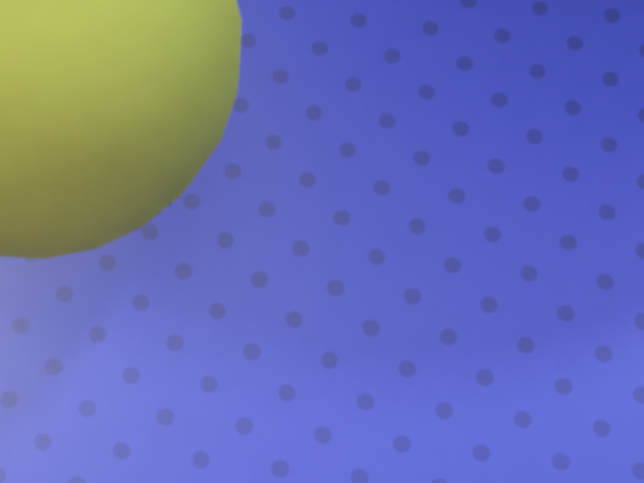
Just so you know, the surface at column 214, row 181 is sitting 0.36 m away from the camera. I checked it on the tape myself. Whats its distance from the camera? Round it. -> That's 0.36 m.
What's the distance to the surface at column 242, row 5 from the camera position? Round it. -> Depth: 0.38 m.
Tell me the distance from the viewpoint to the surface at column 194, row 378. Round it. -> 0.34 m.
